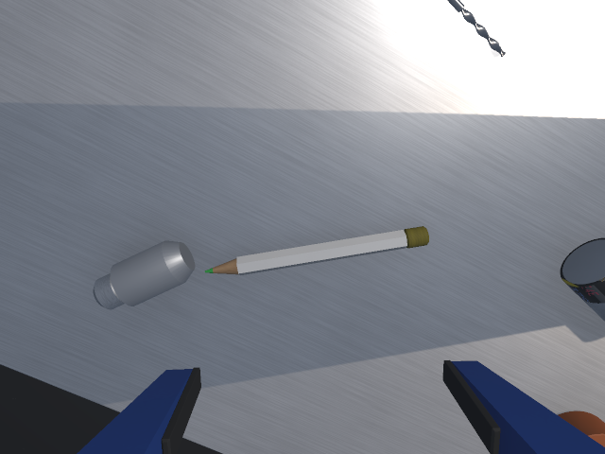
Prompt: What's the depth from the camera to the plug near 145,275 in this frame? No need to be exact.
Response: The distance between the lens and the plug near 145,275 is 0.2 meters.

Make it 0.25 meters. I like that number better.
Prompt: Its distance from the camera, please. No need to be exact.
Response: The scene depth at the plug near 145,275 is 0.2 meters.

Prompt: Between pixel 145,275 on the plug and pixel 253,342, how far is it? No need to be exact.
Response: Measured in 3D, the distance from pixel 145,275 on the plug to pixel 253,342 is 0.07 meters.

